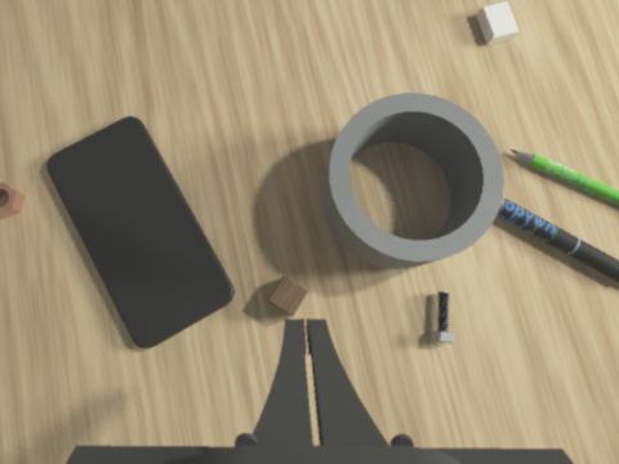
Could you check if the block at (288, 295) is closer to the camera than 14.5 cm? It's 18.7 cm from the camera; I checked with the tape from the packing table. No
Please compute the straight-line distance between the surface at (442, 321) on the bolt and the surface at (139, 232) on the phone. 14.5 cm
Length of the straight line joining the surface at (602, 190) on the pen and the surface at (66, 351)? 26.4 cm
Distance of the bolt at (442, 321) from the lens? 19.6 cm
